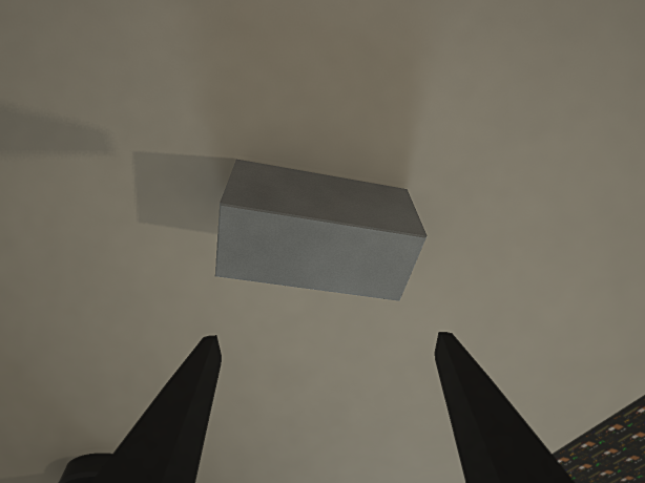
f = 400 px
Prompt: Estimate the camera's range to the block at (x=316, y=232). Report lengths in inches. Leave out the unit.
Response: 7.2

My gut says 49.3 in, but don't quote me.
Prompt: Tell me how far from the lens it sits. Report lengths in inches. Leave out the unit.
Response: 7.2

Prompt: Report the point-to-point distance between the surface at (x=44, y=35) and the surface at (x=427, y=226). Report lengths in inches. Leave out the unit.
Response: 8.4

